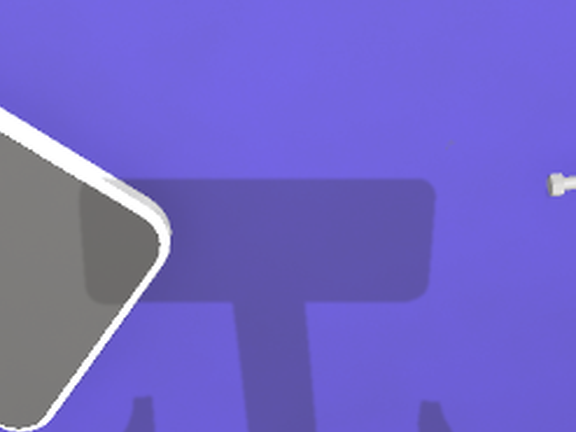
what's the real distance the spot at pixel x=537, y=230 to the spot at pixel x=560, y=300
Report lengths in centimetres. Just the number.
2.1
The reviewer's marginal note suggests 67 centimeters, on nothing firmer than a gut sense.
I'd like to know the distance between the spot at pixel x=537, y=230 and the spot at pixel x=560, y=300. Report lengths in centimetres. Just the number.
2.1
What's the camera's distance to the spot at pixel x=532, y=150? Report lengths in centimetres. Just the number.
22.2
